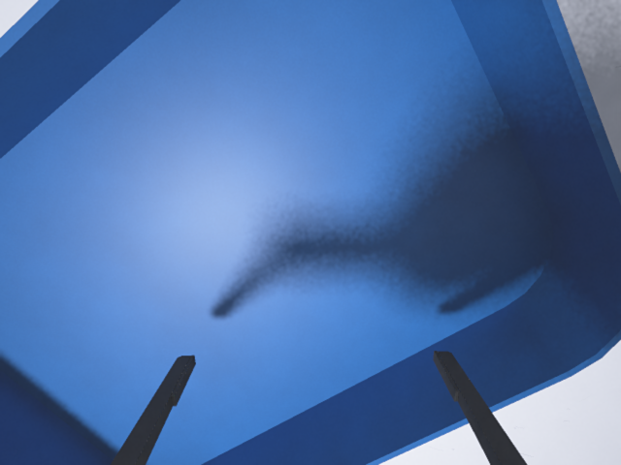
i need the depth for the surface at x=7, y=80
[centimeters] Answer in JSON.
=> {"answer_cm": 10.2}
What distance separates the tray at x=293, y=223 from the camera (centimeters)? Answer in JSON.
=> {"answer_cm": 15.5}
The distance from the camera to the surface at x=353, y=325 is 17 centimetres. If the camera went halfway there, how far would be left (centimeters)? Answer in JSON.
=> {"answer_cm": 8.5}
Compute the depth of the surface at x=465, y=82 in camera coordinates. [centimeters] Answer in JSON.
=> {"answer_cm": 13.2}
